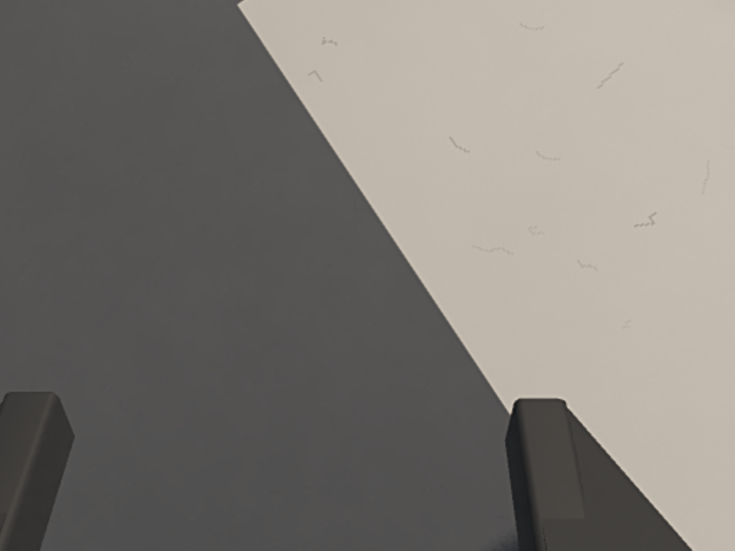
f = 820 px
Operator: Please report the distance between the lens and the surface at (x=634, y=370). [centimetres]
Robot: ~19.7 centimeters
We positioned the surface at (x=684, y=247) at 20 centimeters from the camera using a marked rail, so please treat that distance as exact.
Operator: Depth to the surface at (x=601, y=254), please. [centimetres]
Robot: ~20.3 centimeters
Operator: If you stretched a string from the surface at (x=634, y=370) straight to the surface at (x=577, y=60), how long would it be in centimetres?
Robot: ~8 centimeters
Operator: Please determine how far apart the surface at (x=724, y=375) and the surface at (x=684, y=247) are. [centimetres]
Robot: ~3.2 centimeters
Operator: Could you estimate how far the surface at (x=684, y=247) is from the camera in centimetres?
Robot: 20 centimeters
